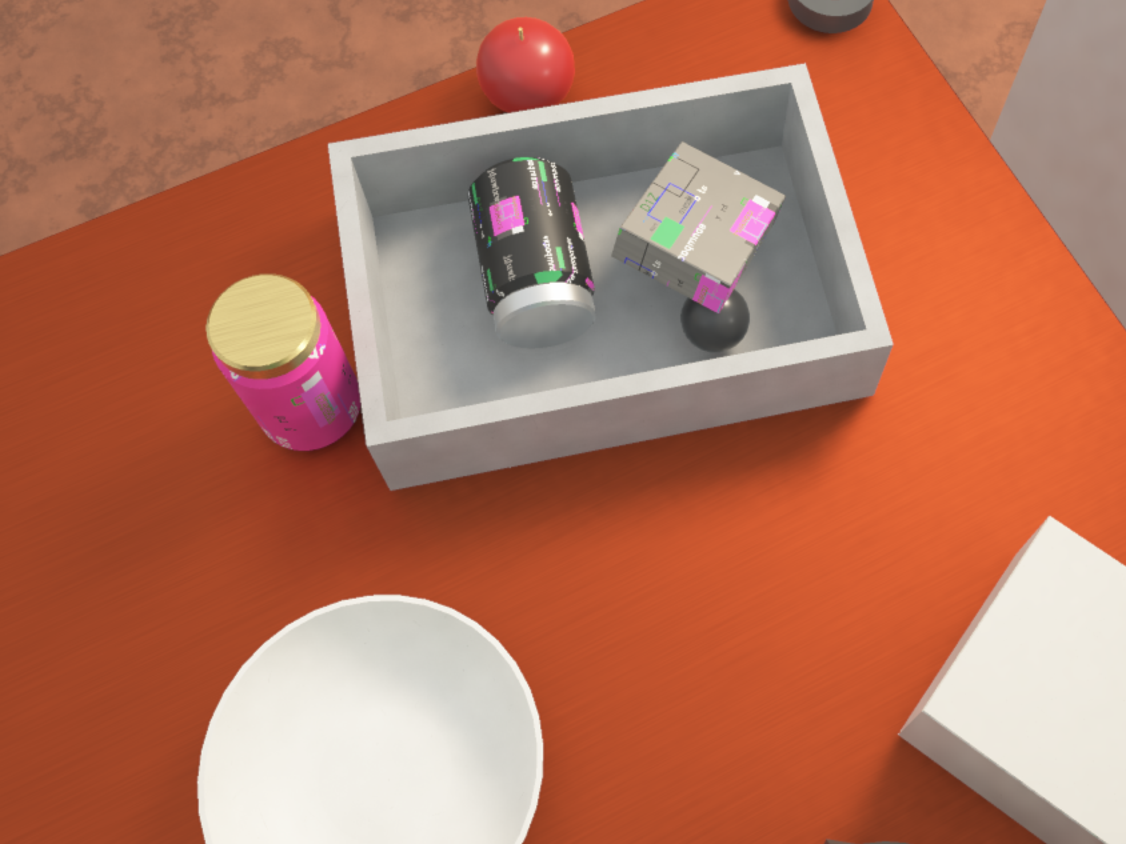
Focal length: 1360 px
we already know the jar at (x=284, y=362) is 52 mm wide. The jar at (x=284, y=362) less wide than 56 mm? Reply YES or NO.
YES
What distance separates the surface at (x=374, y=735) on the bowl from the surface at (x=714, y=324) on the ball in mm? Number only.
265
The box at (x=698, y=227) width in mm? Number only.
67
